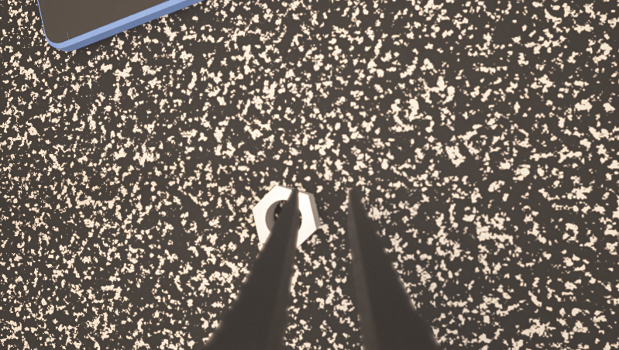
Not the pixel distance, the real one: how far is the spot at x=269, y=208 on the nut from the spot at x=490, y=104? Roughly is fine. 11 cm
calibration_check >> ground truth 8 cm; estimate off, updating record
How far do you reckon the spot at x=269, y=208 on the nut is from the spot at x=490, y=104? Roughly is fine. 8 cm
